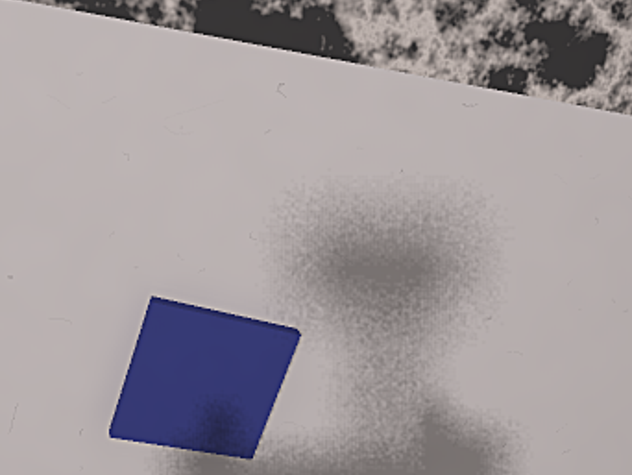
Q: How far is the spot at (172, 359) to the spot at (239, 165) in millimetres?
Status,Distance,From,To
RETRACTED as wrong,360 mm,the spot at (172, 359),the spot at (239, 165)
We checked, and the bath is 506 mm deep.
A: 69
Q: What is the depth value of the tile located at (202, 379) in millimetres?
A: 252
